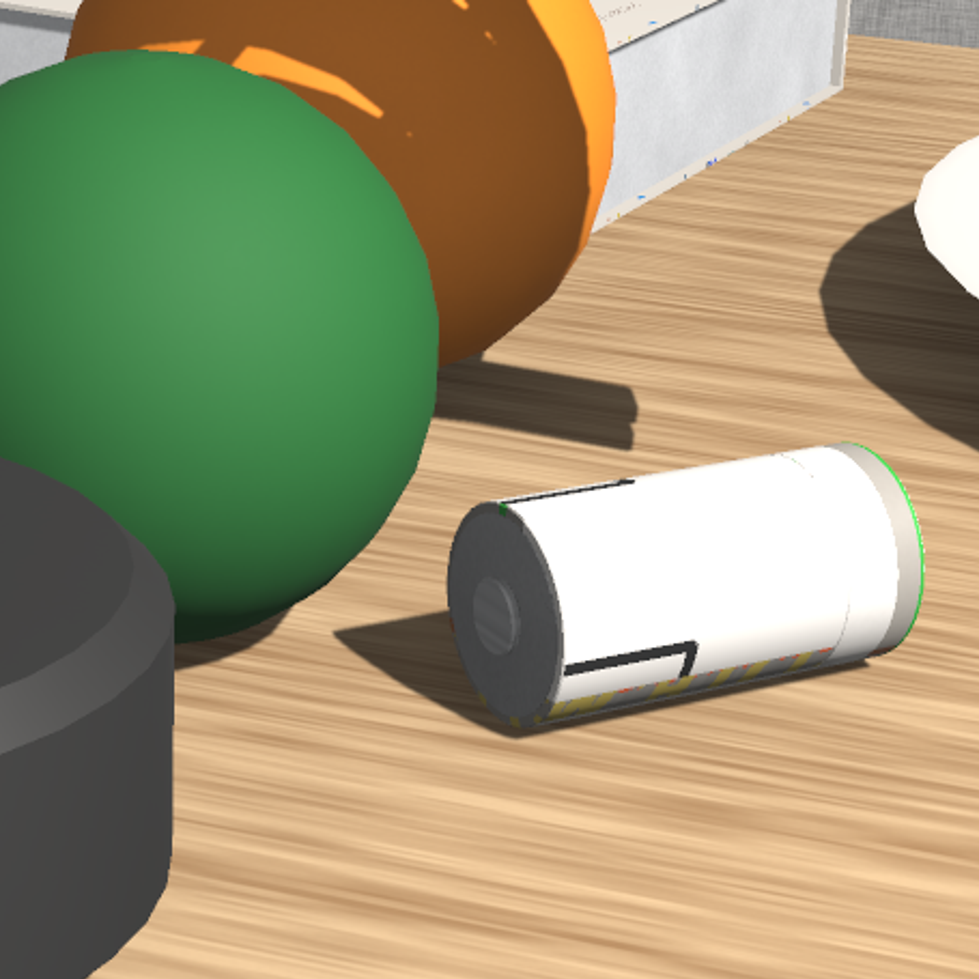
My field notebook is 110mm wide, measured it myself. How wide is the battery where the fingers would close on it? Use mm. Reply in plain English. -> Just about 25mm.
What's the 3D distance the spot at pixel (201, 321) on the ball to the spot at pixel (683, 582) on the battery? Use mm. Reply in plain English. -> 62mm
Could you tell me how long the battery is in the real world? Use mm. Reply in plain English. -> Maybe 56mm.
